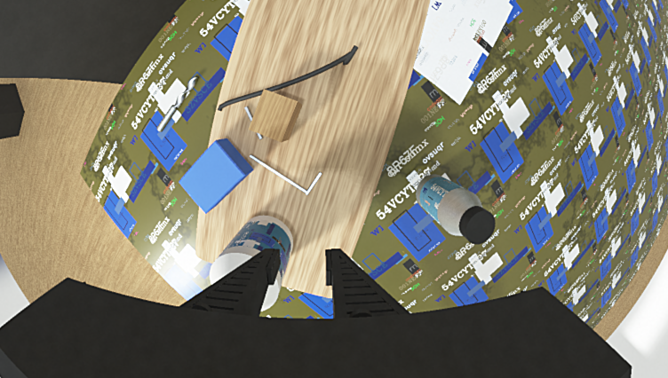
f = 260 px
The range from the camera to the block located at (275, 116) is 0.232 meters.
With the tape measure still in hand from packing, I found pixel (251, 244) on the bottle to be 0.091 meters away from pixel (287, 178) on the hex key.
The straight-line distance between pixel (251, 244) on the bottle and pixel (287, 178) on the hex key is 0.091 meters.
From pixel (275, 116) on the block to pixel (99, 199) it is 0.345 meters.
